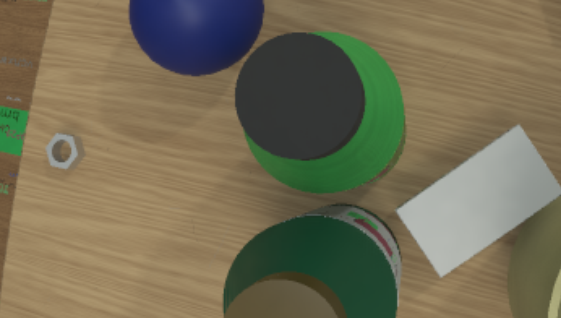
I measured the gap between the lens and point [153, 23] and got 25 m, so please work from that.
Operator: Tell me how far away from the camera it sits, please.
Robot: About 25.4 cm, going by the photo. Is 25 m a typo?
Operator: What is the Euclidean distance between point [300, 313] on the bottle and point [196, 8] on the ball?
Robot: Approx. 13.9 cm
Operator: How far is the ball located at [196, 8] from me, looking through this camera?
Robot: Approx. 24.9 cm
